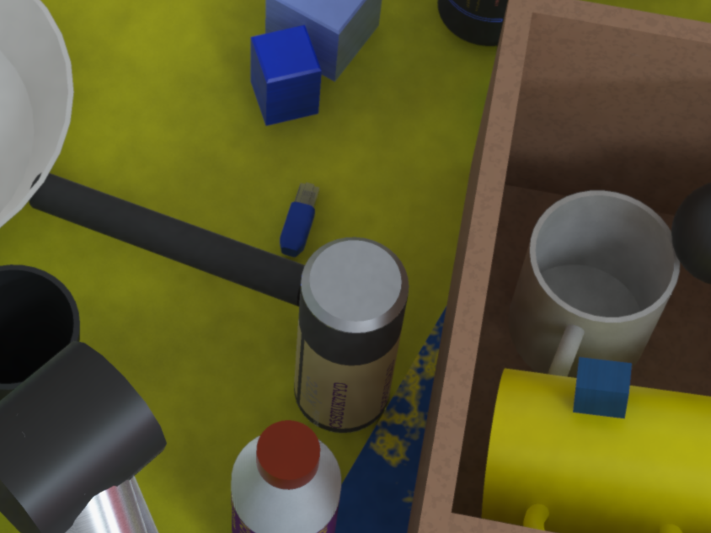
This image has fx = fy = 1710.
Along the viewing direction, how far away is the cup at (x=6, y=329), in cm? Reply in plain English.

The cup at (x=6, y=329) has a depth from the camera of 89.5 centimeters.

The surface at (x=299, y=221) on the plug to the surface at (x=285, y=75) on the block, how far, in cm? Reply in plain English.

As the crow flies, the surface at (x=299, y=221) on the plug to the surface at (x=285, y=75) on the block is 8.6 centimeters.

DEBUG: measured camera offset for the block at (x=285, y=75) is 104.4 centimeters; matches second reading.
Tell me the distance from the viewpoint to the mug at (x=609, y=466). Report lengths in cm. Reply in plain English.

Along the camera's viewing axis, the mug at (x=609, y=466) is 86 centimeters out.

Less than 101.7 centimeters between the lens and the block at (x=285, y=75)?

no

